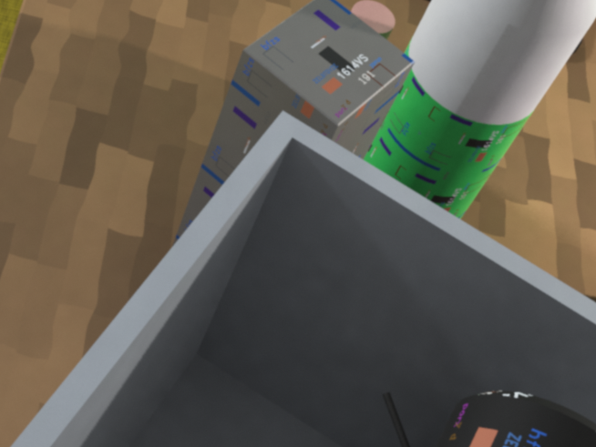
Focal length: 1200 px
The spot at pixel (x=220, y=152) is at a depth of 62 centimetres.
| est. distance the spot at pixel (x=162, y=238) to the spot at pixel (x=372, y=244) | 20.8 centimetres |
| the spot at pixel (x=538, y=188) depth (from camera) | 83.7 centimetres |
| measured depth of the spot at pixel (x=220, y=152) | 62 centimetres |
